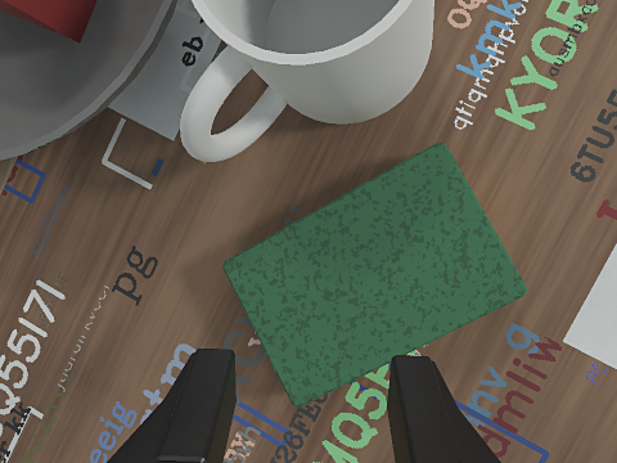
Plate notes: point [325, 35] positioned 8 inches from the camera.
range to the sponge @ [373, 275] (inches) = 7
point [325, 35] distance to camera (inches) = 8
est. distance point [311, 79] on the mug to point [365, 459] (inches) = 5
